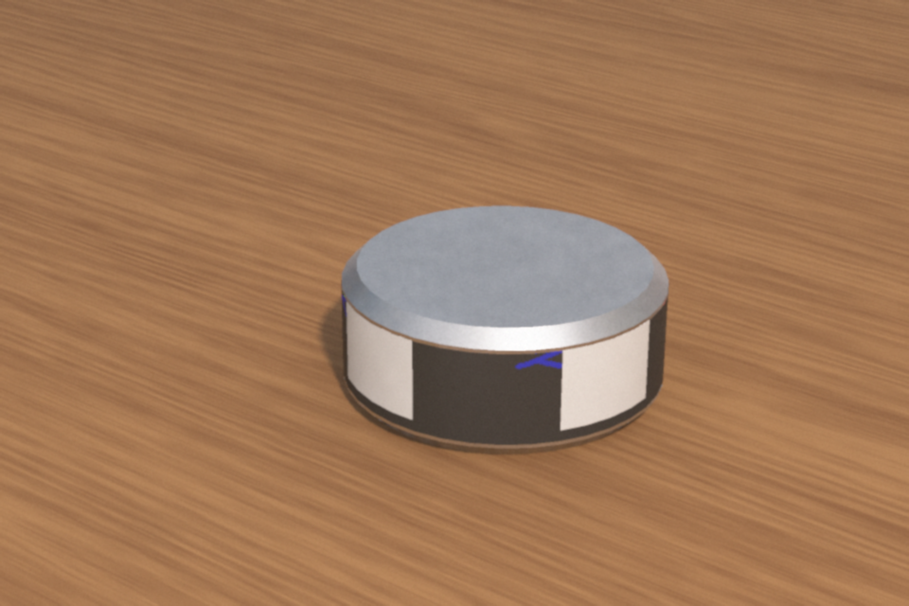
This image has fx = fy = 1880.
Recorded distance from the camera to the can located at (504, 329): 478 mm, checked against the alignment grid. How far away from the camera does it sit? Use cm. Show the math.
Distance = 47.8 cm (as stated)
No estimate is needed, so the answer is 47.8 cm.
